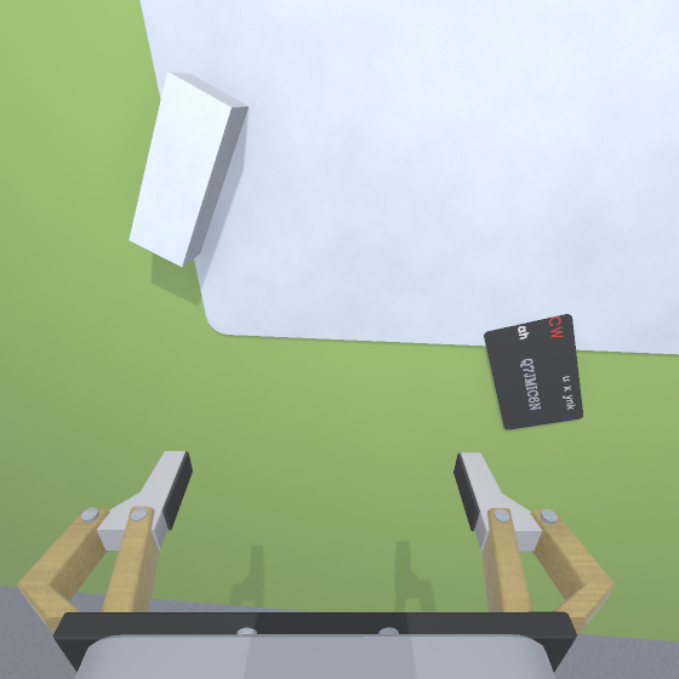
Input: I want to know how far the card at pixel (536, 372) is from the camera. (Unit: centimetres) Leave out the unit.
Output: 29
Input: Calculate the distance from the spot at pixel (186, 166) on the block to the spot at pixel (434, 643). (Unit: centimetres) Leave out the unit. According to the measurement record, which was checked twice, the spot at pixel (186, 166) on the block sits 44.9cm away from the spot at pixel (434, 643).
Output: 44.9
